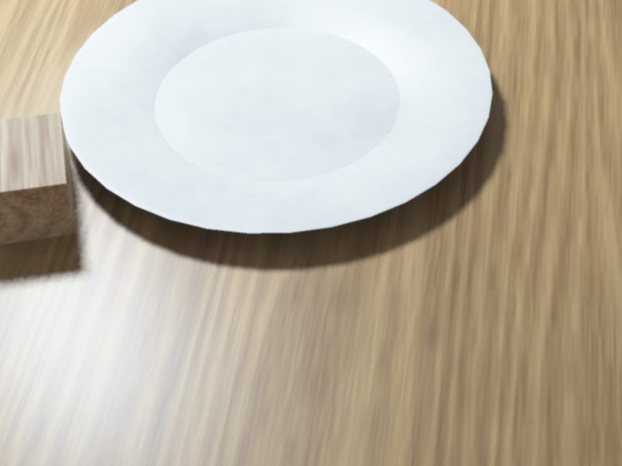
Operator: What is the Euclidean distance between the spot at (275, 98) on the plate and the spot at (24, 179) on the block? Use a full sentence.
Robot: The direct distance between the spot at (275, 98) on the plate and the spot at (24, 179) on the block works out to 16.8 centimetres.
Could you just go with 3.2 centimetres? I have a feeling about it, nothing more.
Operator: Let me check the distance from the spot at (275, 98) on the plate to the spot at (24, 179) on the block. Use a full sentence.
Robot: The direct distance between the spot at (275, 98) on the plate and the spot at (24, 179) on the block works out to 16.8 centimetres.
